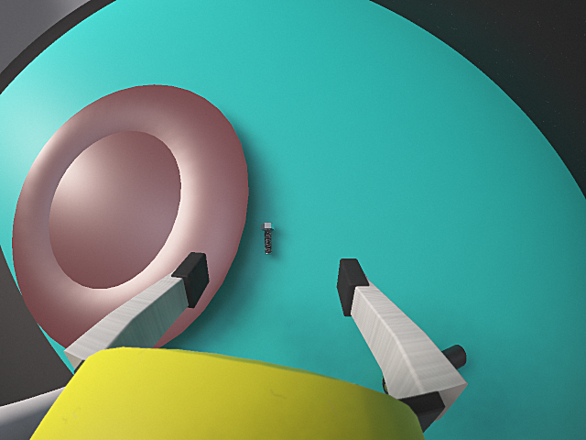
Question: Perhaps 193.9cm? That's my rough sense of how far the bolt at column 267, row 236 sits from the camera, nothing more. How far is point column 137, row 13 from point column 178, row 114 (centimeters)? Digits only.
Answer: 32.9

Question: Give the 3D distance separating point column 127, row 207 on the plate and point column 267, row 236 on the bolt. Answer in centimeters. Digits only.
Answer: 11.2

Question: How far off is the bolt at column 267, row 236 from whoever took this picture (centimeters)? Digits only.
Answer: 16.8

